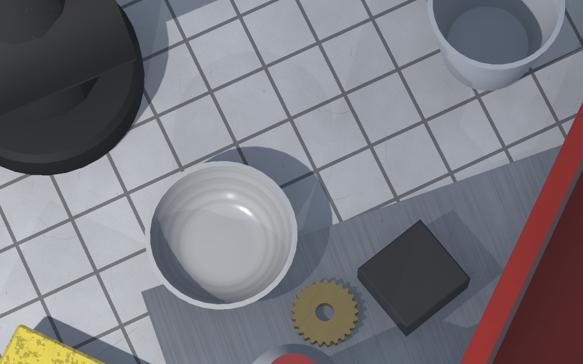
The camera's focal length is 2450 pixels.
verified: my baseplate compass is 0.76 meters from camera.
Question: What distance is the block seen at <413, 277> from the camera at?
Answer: Depth: 1.39 meters.

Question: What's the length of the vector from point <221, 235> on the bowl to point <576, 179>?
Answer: Approximately 0.21 meters.

